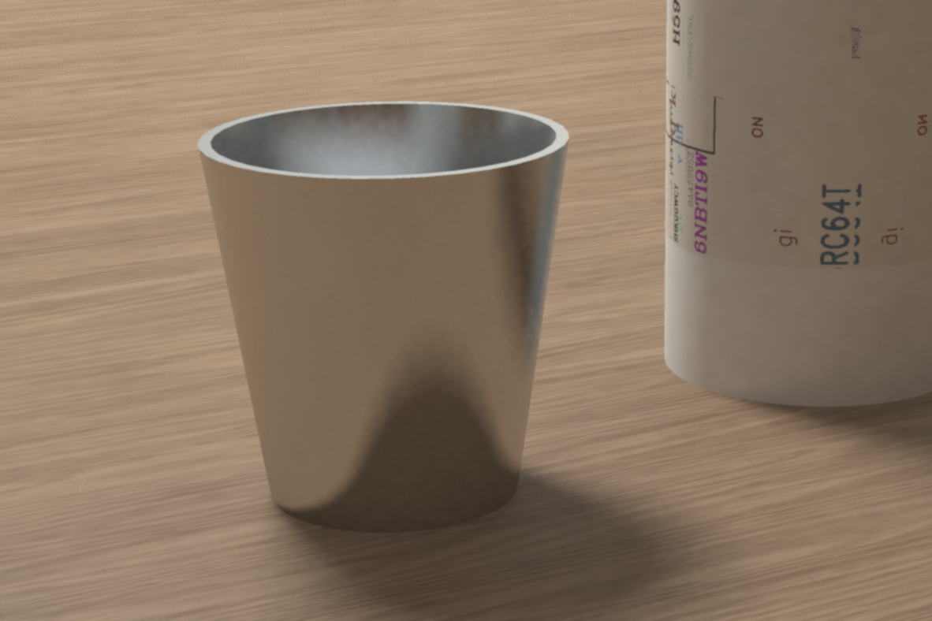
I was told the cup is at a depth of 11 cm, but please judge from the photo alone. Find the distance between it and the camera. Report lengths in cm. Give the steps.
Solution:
Actual span ≈ 7.4 cm
Edges: (234, 317), (542, 317)
Span in the image = 542 − 234 = 308 px
Focal length ≈ 2210 px
Depth = focal length × actual span / span in the image = 2210 × 7.4 / 308 = 53.1 cm
